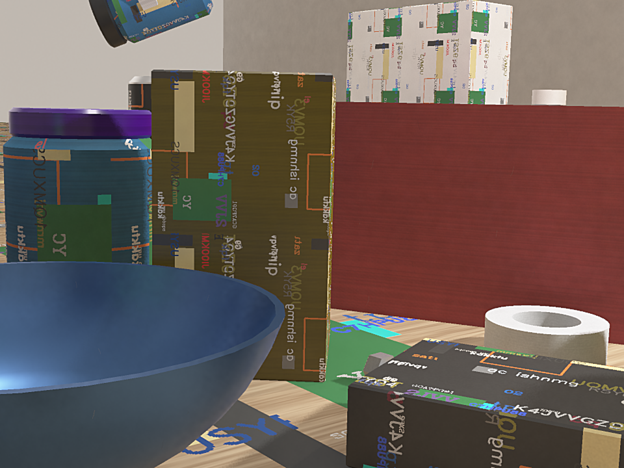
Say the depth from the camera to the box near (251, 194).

approximately 35.6 centimetres

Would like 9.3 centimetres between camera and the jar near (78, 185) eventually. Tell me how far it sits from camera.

approximately 43 centimetres

